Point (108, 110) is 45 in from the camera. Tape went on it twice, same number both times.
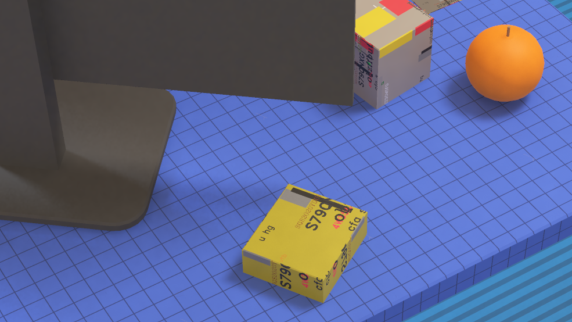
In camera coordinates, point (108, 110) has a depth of 45 in.
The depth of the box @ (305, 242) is 40 in.
